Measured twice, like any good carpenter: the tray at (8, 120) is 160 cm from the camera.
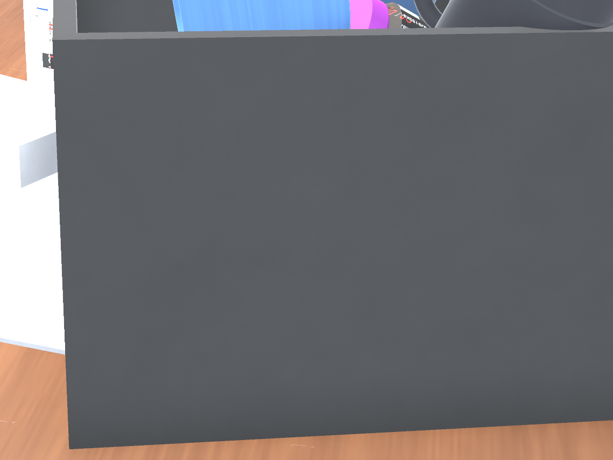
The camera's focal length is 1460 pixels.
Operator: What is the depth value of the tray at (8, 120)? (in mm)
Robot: 1600mm
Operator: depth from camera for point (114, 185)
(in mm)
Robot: 930mm
